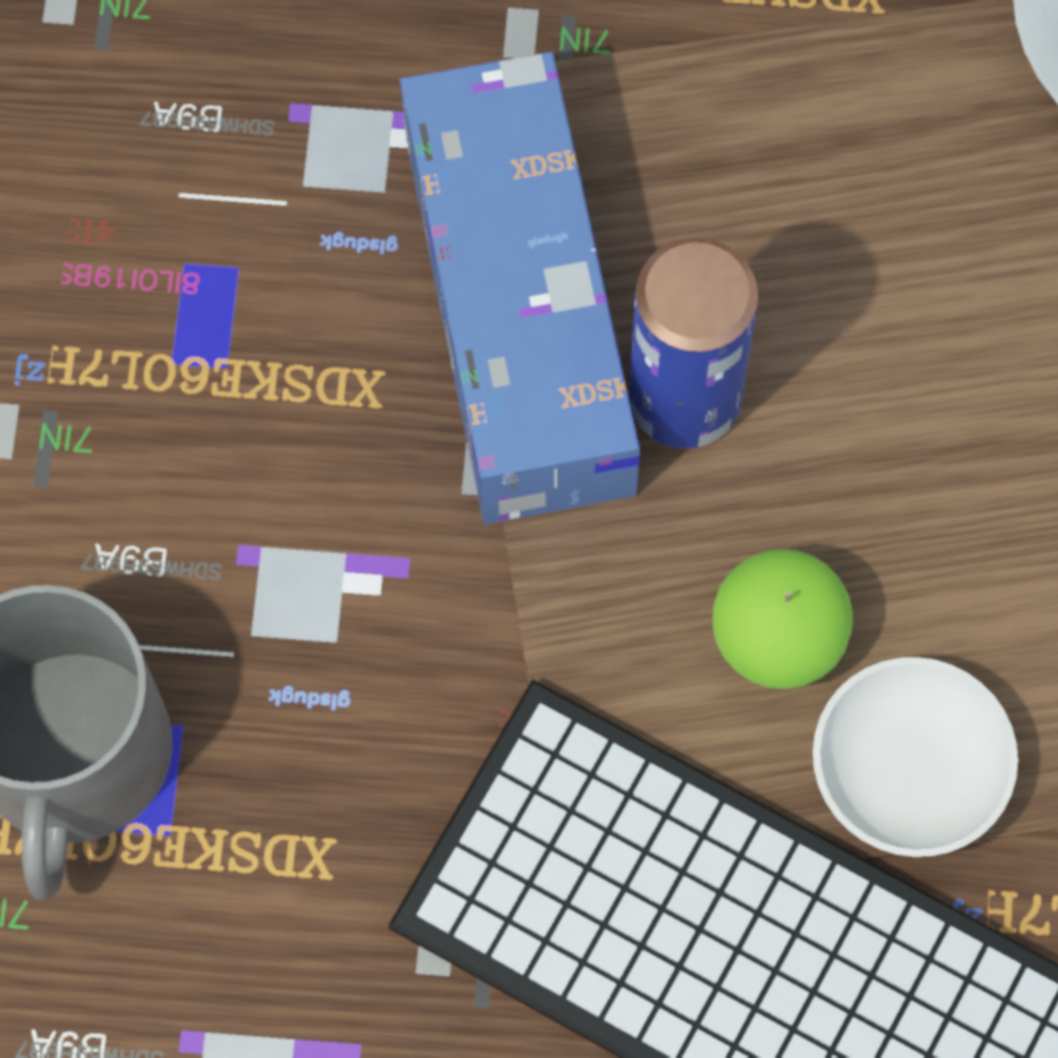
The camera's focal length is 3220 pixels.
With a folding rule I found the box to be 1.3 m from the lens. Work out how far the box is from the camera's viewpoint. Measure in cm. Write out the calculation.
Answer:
Depth = 130.0 cm (given)
So the depth is 130.0 cm.
